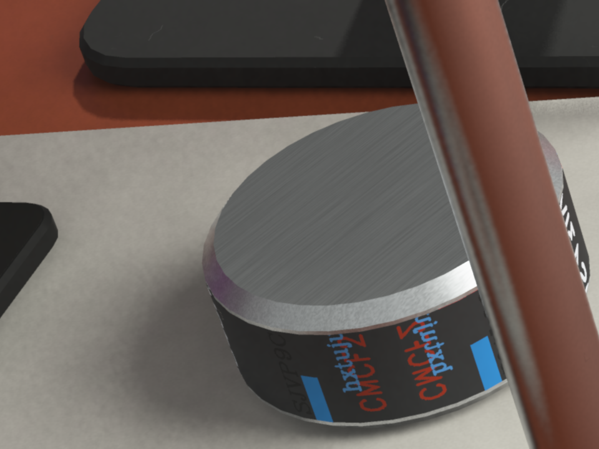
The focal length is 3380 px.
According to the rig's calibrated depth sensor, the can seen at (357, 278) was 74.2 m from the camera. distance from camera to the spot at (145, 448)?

The depth is 77.4 centimeters.

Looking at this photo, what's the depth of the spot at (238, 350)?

The depth is 76.5 centimeters.

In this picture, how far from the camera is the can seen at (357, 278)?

74.2 m can't be right. It looks like about 74.2 centimeters.

